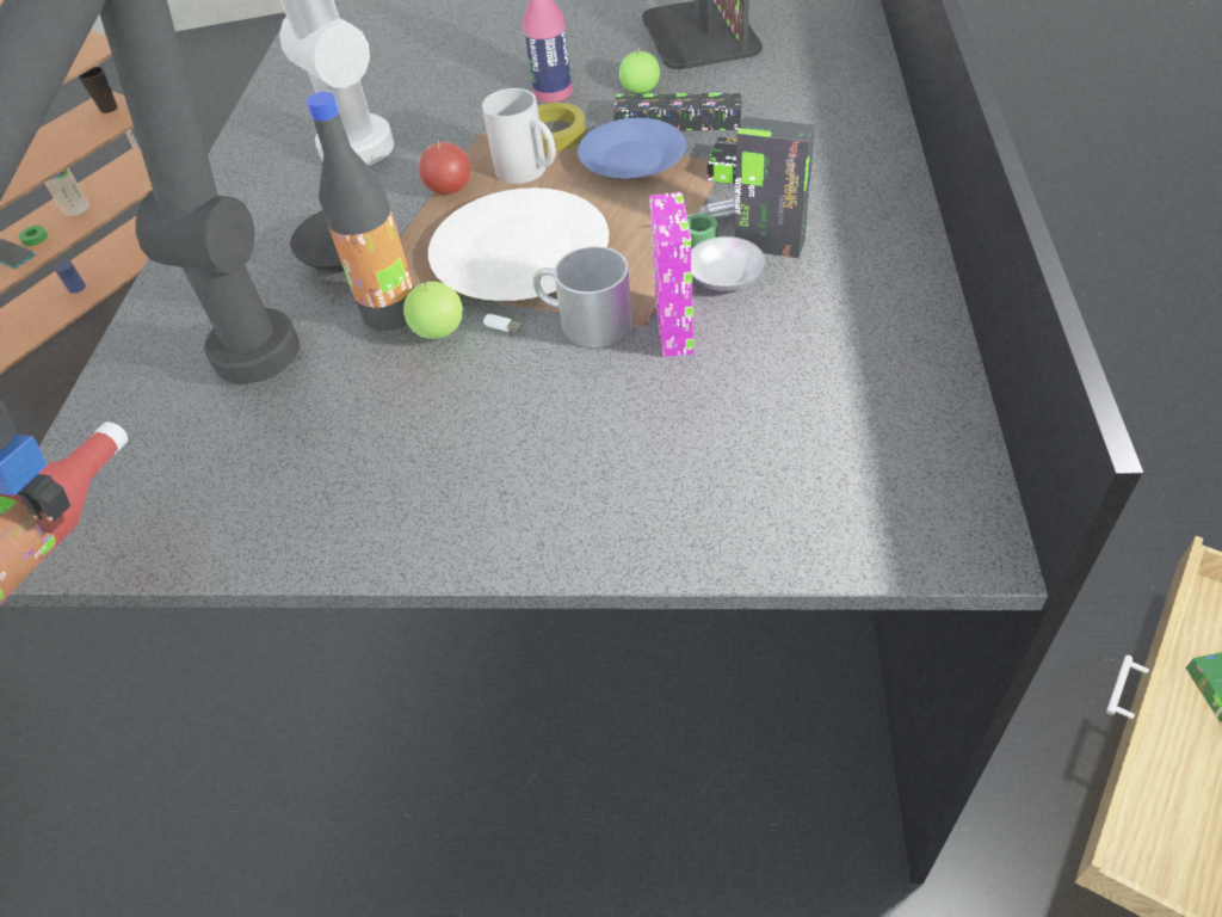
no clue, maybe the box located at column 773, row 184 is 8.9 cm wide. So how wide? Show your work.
Depth ≈ 120.2 cm
Opposite edges: (736, 184), (808, 191)
Apparent size = √((808 - 736)² + (191 - 184)²) = 72 px
Focal length ≈ 960 px
Actual size = depth · apparent size / focal length = 120.2 · 72 / 960 = 9.0 cm
